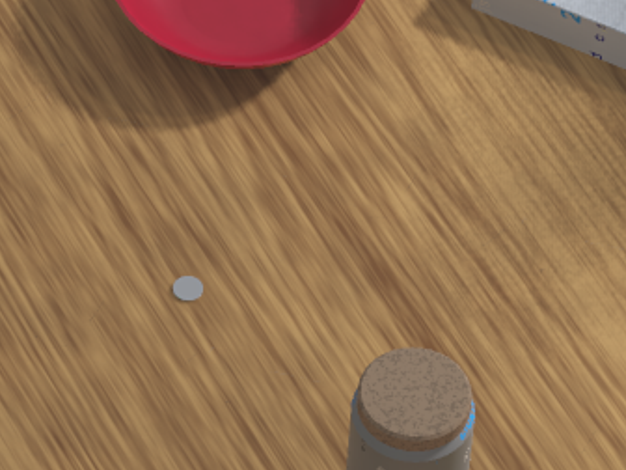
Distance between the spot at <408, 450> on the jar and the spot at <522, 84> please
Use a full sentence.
The straight-line distance between the spot at <408, 450> on the jar and the spot at <522, 84> is 40 centimeters.
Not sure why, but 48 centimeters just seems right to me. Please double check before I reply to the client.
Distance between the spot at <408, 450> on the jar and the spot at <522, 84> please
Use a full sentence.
The straight-line distance between the spot at <408, 450> on the jar and the spot at <522, 84> is 40 centimeters.
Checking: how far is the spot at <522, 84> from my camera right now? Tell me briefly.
The camera depth at the spot at <522, 84> is 349 centimeters.
